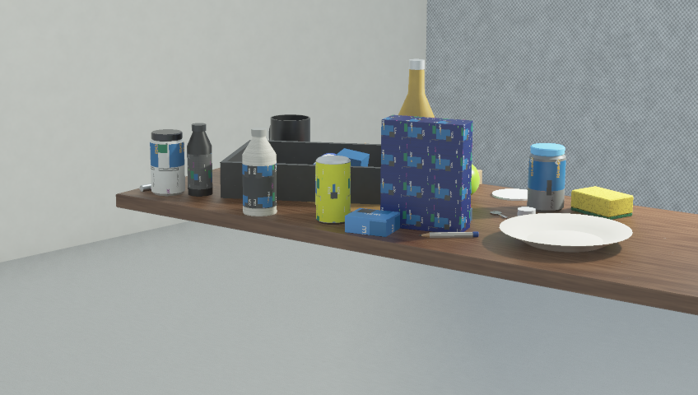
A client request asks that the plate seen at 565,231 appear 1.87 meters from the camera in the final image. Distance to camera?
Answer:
~2.34 meters
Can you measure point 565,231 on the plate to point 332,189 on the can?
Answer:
~0.44 meters
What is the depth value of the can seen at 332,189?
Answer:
~2.38 meters
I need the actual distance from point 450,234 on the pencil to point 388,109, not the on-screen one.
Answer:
~4.35 meters
